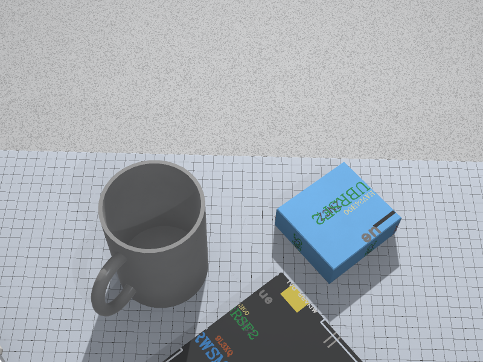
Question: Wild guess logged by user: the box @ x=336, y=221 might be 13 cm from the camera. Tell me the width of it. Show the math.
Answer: Depth ≈ 60.0 cm
Edge pixels: (298, 250), (373, 191)
Size in the image = √((373 - 298)² + (250 - 191)²) = 95 px
Focal length ≈ 700 px
Physical size = depth × size in the image / focal length = 60.0 × 95 / 700 = 8.1 cm
